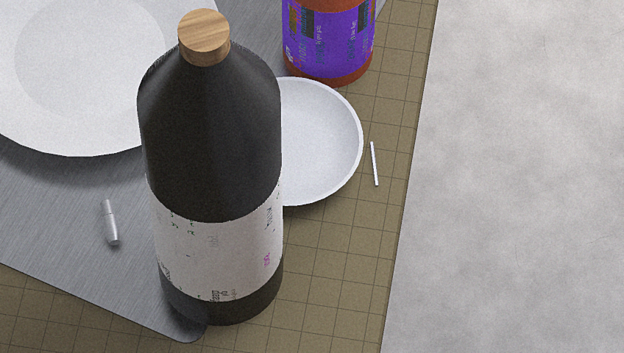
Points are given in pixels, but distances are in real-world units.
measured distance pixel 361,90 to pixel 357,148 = 0.07 m
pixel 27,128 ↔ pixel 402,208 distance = 0.28 m
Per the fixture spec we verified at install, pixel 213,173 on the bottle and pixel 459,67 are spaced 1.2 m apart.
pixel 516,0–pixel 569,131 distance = 0.19 m
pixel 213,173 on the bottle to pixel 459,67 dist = 1.2 m
